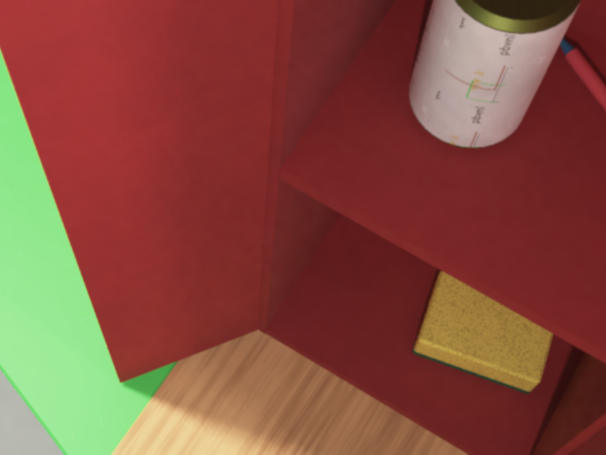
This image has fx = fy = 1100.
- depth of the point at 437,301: 84.1 cm.
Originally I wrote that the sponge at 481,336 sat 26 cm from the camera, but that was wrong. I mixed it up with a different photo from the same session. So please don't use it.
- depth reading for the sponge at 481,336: 83.2 cm.
